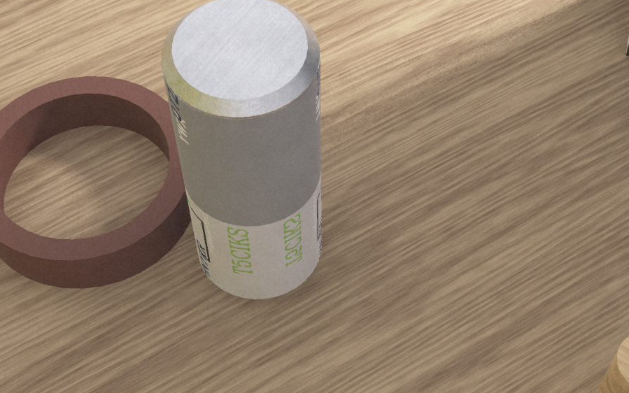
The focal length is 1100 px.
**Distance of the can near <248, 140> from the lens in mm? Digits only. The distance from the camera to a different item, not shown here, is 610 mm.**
365

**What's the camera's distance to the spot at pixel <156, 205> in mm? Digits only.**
462

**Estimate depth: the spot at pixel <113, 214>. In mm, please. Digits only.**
488

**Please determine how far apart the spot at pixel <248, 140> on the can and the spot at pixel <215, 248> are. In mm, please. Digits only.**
80

